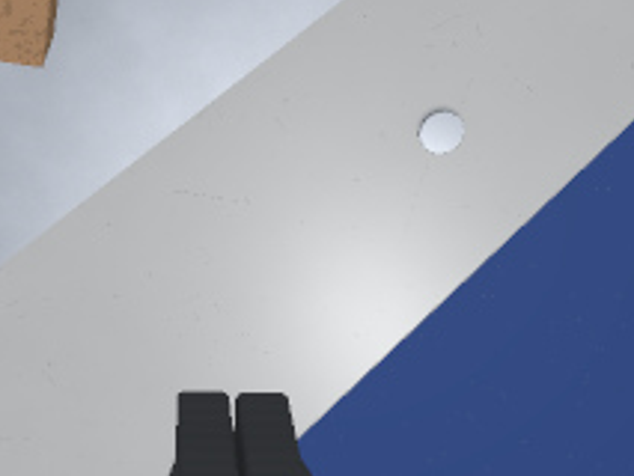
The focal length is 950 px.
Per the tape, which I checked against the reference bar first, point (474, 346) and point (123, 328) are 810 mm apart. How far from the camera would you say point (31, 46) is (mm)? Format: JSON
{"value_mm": 286}
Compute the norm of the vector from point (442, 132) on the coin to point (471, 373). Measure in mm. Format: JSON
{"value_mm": 832}
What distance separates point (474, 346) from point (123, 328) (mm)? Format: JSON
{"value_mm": 810}
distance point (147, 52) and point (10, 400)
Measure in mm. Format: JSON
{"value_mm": 164}
